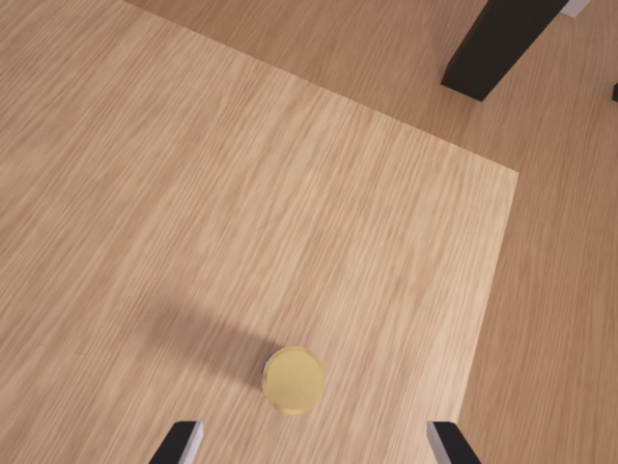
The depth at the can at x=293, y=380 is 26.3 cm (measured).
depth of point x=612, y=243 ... 122.2 cm.
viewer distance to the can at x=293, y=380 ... 26.3 cm.
